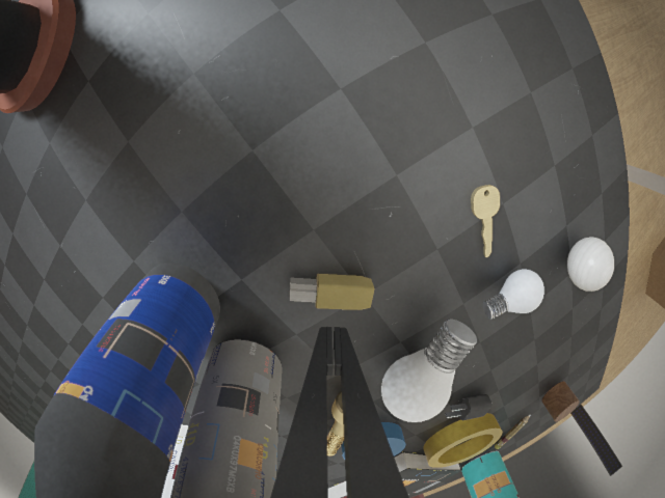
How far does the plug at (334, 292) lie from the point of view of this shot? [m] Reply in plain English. Depth: 0.152m.
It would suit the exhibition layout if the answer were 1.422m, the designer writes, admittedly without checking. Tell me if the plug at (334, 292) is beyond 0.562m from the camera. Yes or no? no
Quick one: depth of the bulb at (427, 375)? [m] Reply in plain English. I'd estimate 0.158m.
